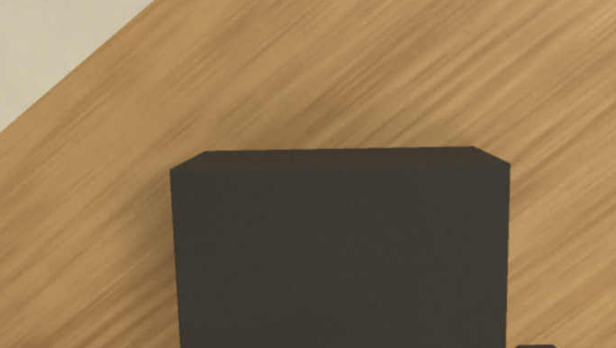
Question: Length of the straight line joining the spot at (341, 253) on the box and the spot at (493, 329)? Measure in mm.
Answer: Roughly 61 millimeters in a straight line.

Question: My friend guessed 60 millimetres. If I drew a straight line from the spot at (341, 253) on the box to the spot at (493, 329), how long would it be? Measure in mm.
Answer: That's roughly 61 millimeters.

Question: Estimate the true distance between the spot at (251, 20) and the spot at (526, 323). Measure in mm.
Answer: It comes to 183 millimeters.

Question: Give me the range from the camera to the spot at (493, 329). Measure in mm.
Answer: Depth: 202 millimeters.

